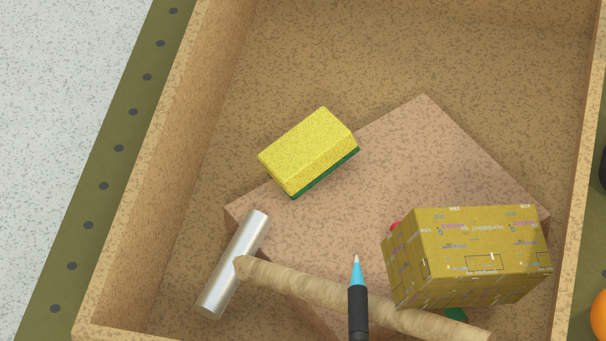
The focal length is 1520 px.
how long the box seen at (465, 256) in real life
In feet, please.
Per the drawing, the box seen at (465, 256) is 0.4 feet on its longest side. 0.4 feet
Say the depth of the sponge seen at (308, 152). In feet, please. 4.1 feet
